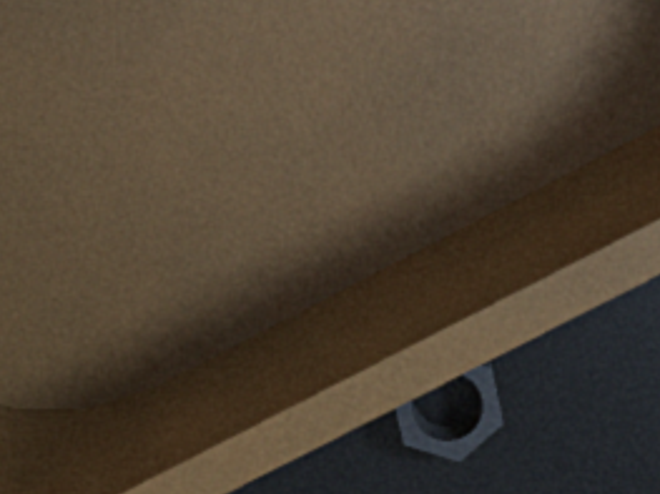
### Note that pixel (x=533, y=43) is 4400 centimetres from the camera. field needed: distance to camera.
It looks closer to 18.1 centimetres, so I'd double-check that 4400 centimetres.

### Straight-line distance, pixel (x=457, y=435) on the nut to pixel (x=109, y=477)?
5.5 centimetres

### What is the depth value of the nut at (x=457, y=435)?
18.7 centimetres

